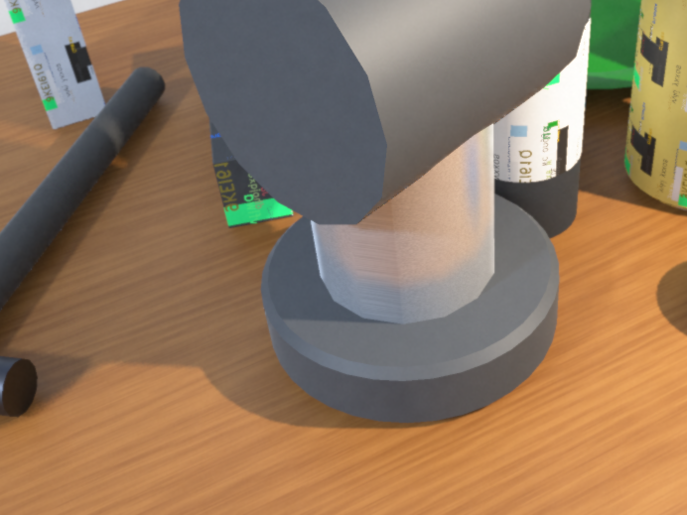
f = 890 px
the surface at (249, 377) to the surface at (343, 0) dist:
206 millimeters.
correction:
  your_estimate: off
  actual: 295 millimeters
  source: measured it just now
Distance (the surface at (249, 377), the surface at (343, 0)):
295 millimeters.
